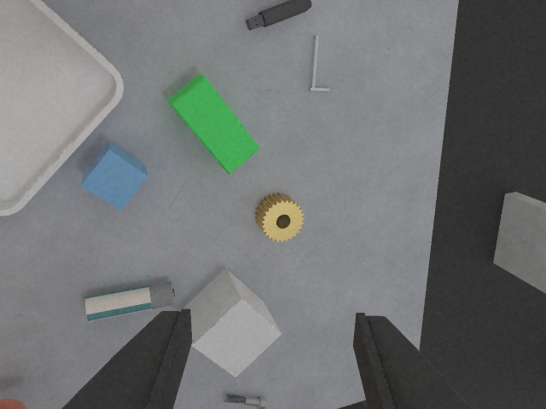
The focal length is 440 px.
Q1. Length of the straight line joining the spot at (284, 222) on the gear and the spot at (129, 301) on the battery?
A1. 0.147 m

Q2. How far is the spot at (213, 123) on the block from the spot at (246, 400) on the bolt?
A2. 0.294 m

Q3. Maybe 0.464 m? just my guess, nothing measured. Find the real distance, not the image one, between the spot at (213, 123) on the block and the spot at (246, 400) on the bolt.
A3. 0.294 m

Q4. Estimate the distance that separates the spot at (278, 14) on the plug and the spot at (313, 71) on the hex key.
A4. 0.055 m

